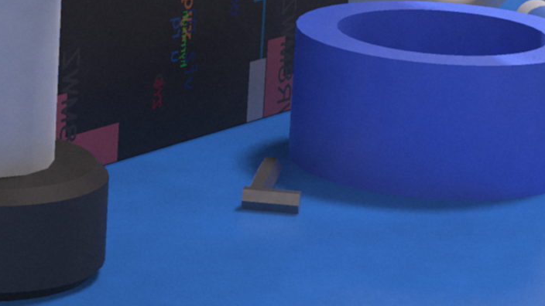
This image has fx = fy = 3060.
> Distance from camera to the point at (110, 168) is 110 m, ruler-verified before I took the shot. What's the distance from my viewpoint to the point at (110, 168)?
I think there's been a mix-up: it looks like 107.4 cm, not 110 m.
